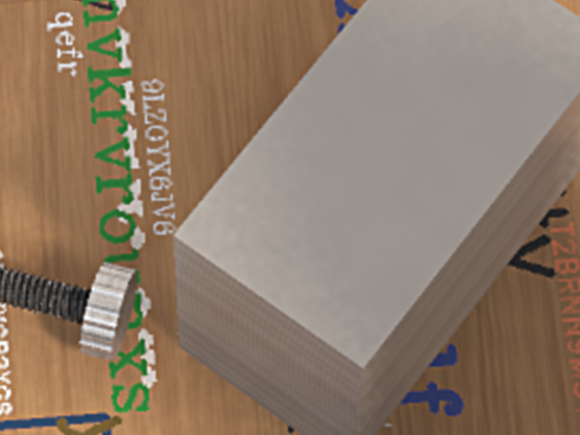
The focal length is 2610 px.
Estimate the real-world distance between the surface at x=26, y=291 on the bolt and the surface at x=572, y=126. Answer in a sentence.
The 3D distance between the surface at x=26, y=291 on the bolt and the surface at x=572, y=126 comes to 4.5 in.
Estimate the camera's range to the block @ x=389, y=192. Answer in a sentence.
The range from the camera to the block @ x=389, y=192 is 19.1 in.
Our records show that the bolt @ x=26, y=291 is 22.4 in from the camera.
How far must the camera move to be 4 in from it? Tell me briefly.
Going by the figure you gave, it's 18.4 in.
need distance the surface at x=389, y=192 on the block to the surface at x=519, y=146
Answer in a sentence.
Measured point to point, the surface at x=389, y=192 on the block and the surface at x=519, y=146 are 1.1 in apart.
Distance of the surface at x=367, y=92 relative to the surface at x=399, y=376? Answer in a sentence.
A straight line from the surface at x=399, y=376 to the surface at x=367, y=92 would be 2.5 in long.
